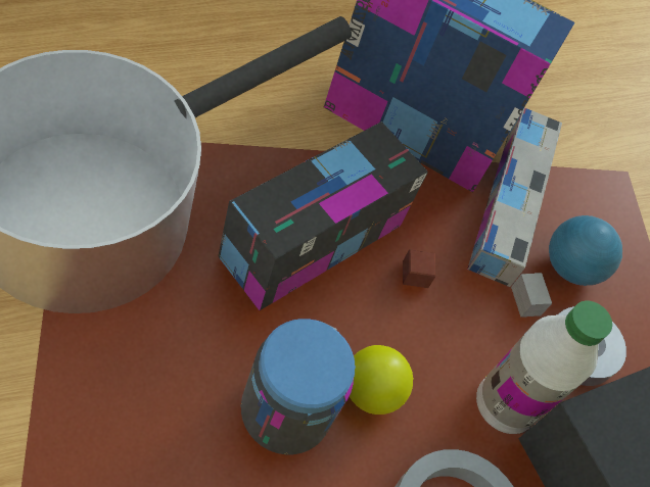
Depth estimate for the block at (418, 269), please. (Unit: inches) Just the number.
31.9

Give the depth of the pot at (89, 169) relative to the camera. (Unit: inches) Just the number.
32.2

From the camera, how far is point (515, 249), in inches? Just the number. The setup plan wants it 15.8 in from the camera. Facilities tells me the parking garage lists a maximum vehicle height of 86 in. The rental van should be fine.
32.5

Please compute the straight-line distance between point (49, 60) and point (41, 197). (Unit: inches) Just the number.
5

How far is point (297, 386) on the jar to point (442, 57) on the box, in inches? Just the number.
13.1

